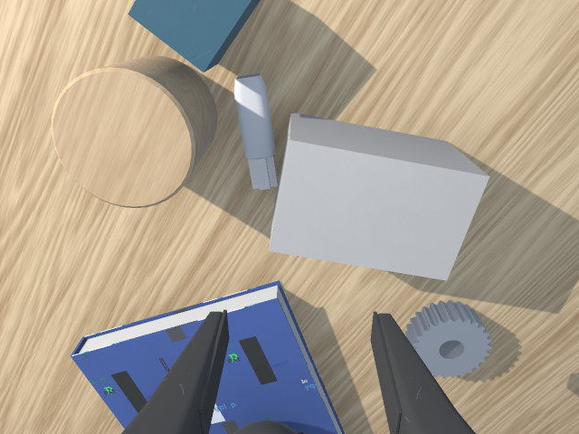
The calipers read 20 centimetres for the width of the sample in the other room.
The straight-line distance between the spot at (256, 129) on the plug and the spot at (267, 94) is 1.8 centimetres.
